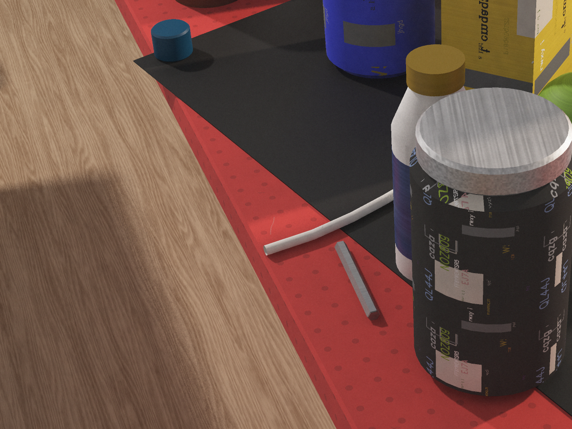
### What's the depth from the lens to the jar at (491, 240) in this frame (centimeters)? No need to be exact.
57

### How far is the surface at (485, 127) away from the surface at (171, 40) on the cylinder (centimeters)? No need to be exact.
39

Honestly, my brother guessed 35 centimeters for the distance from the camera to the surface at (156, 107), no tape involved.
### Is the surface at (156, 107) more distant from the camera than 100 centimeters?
Yes.

